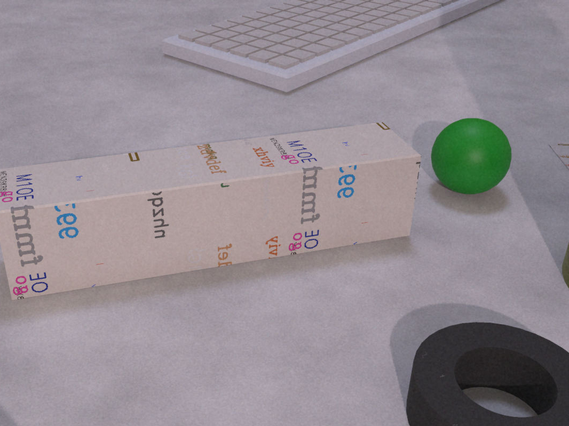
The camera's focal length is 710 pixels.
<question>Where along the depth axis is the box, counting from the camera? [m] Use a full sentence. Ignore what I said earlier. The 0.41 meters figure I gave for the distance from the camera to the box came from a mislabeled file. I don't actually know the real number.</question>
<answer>In camera coordinates, the box has a depth of 0.3 meters.</answer>
